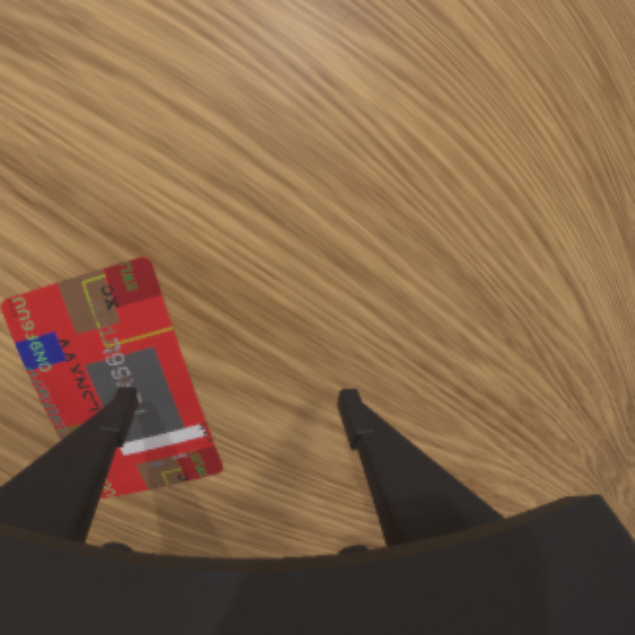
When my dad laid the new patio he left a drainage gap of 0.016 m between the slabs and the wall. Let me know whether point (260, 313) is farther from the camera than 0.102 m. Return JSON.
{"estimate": true}
